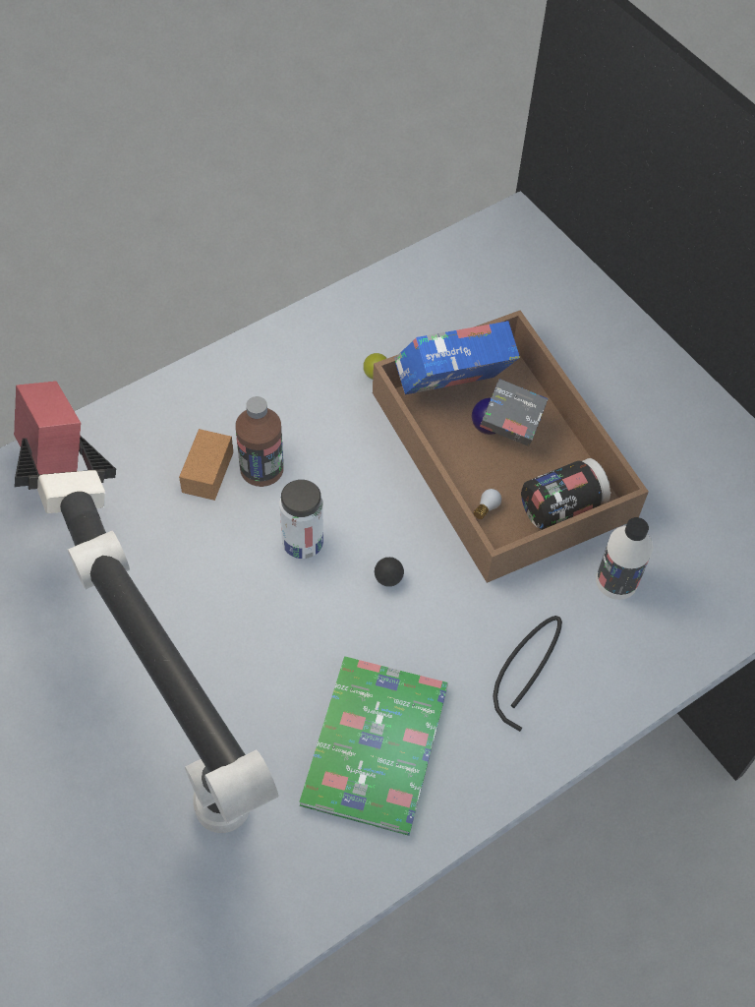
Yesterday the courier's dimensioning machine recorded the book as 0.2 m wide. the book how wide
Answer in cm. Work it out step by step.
Real size = 20.0 cm (as stated)
Answer: 20.0 cm
